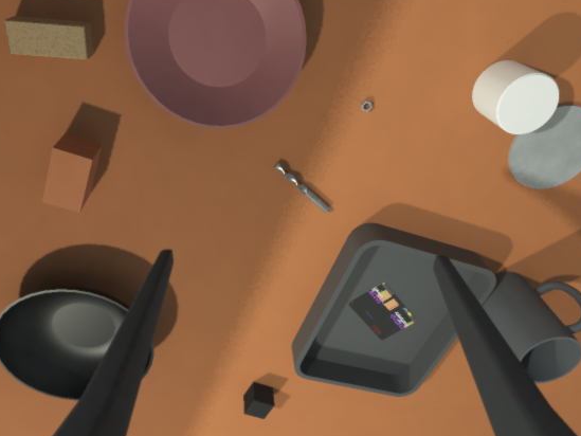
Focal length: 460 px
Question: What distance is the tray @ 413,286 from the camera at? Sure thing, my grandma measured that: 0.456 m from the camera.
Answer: The tray @ 413,286 has a depth from the camera of 0.456 m.

